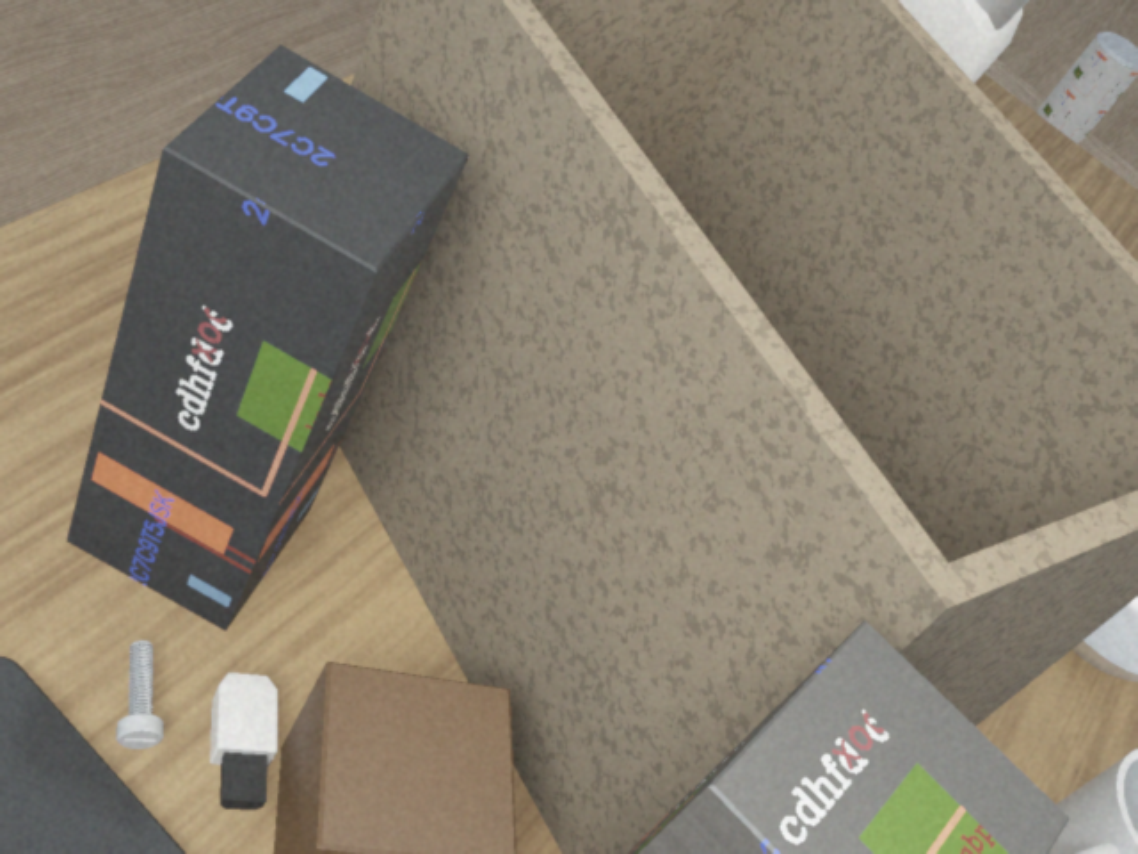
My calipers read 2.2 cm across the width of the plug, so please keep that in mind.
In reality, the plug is 2.2 cm wide.
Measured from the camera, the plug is 48 cm away.
